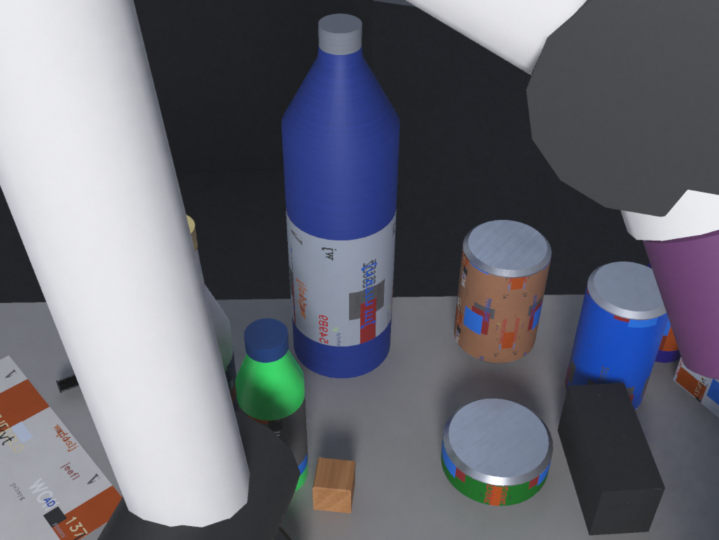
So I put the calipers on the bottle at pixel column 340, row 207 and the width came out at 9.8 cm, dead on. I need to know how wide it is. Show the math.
Actual size ≈ 9.8 cm (as stated)
So the width is 9.8 cm.
